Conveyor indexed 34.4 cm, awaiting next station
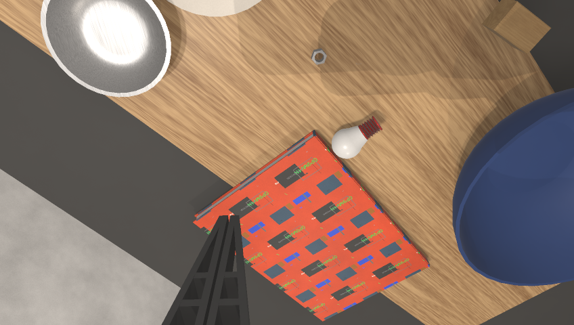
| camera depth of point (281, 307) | 43.3 cm. |
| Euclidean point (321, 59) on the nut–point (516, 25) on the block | 13.1 cm. |
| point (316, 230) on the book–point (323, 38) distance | 17.6 cm. |
